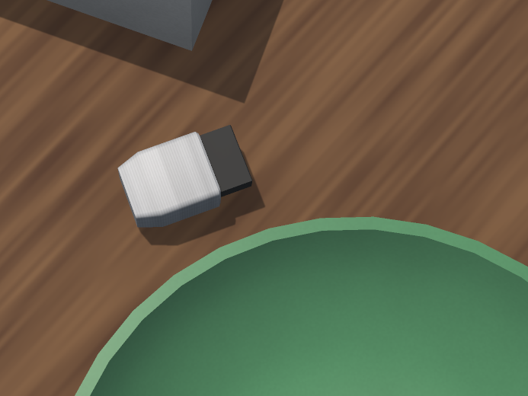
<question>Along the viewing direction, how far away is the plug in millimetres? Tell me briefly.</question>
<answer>Close to 355 mm.</answer>
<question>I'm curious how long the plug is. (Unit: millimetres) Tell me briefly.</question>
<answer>Roughly 31 mm.</answer>
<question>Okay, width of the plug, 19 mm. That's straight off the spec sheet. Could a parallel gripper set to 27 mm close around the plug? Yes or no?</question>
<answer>yes</answer>
